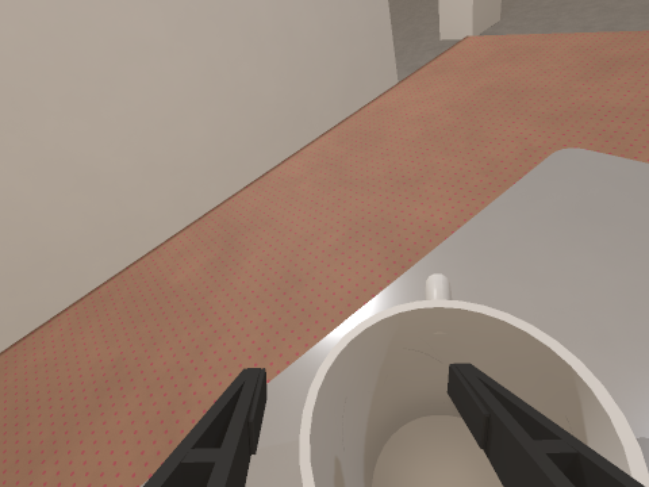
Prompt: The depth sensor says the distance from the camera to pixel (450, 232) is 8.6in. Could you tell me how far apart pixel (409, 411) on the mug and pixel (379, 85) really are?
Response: Approx. 22.4in.

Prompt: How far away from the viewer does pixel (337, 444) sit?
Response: Approx. 3.7in.

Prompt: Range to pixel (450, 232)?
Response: 8.6in.

